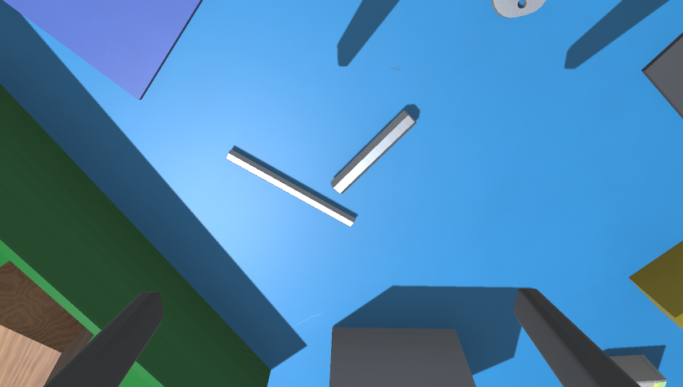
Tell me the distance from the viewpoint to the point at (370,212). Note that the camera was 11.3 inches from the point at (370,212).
11.3 inches

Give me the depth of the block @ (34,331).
9.7 inches

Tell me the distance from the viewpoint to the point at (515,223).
11.4 inches

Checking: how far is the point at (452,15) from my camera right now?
9.2 inches

